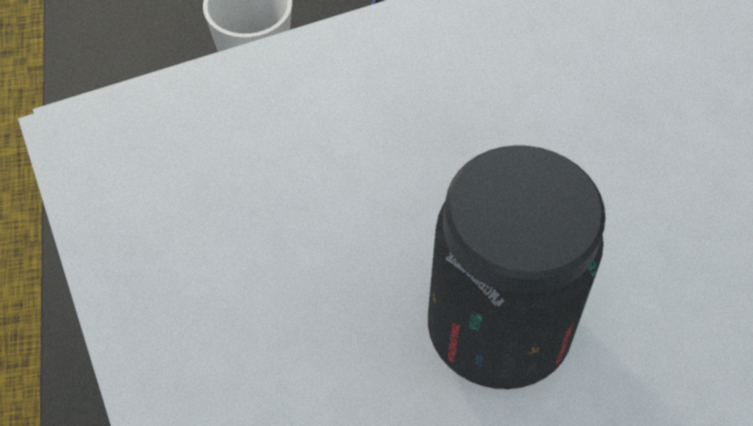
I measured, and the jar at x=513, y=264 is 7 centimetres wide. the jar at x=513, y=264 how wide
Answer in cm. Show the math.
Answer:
Physical span = 7.0 cm, as given
So the width is 7.0 cm.
